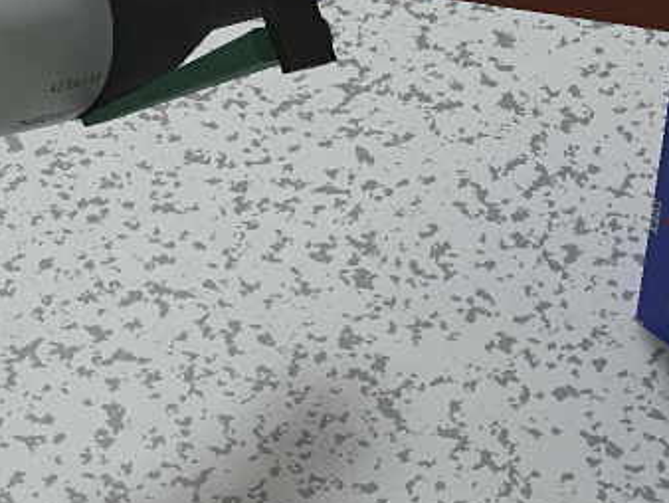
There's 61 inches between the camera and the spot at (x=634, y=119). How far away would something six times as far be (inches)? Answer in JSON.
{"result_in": 366}

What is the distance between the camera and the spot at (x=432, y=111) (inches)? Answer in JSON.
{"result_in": 61.1}

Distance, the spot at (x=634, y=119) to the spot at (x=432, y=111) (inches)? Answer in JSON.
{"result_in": 4.9}

